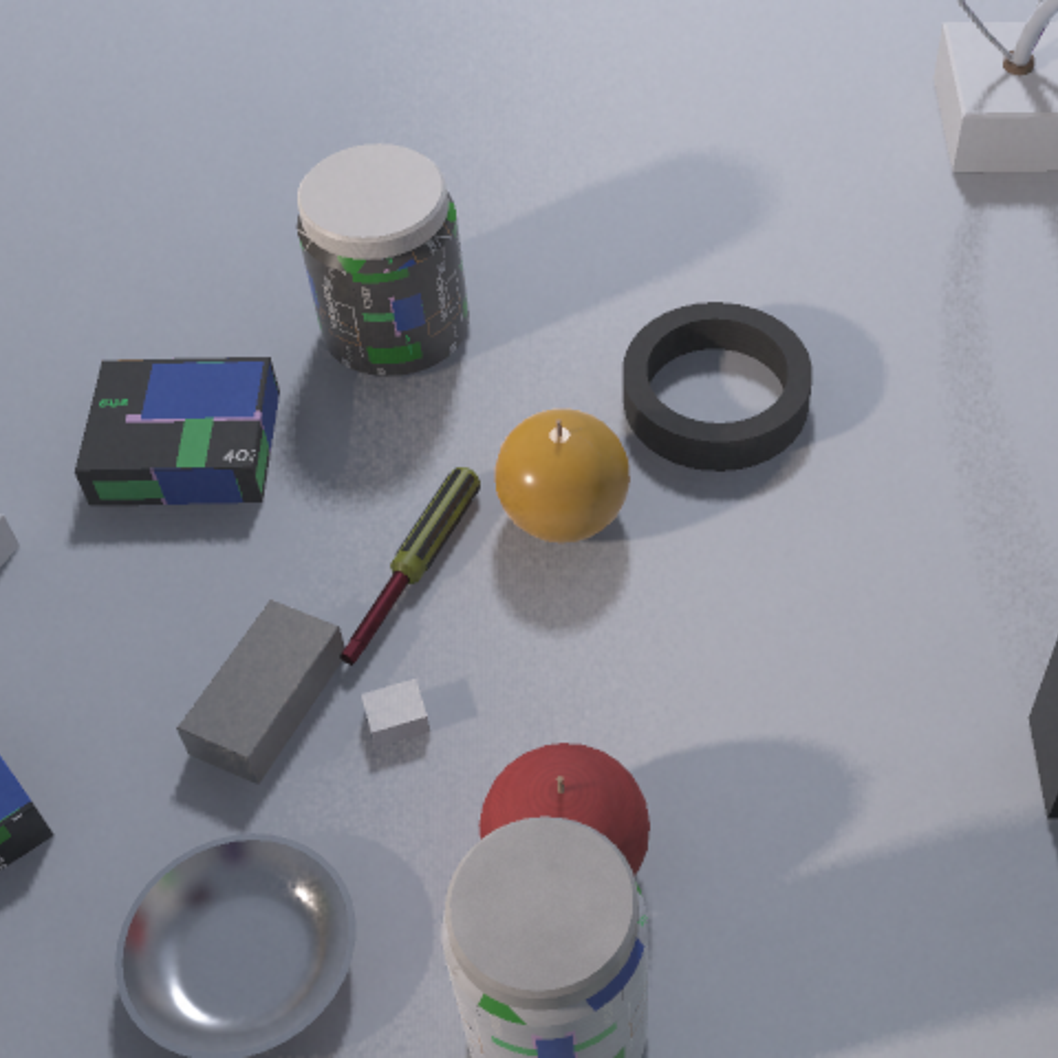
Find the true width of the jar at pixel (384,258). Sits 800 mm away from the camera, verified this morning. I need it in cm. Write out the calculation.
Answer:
Distance = 80.0 cm (your figure)
Edge pixels: (306, 272), (459, 247)
Size in pixels = sqrt((459 - 306)^2 + (272 - 247)^2) = 155 px
Focal length ≈ 1590 px
True size = distance * size in pixels / focal length = 80.0 * 155 / 1590 = 7.8 cm
